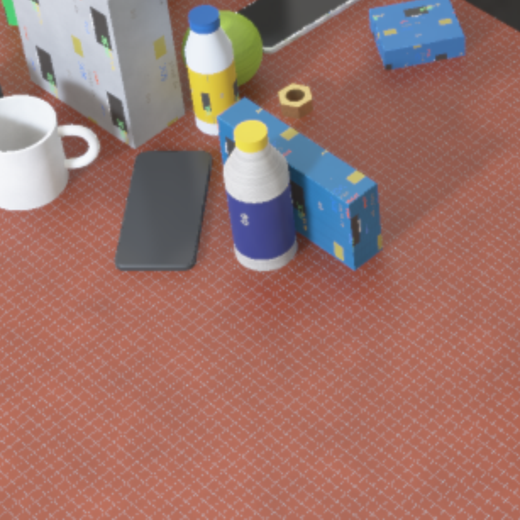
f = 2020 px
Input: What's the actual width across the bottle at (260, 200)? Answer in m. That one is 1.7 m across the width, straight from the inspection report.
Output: I think there's been a mix-up: it looks like 0.06 m, not 1.7 m.
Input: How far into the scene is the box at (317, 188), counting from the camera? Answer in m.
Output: 1.88 m
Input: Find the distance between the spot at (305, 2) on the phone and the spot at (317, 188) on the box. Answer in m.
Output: 0.37 m
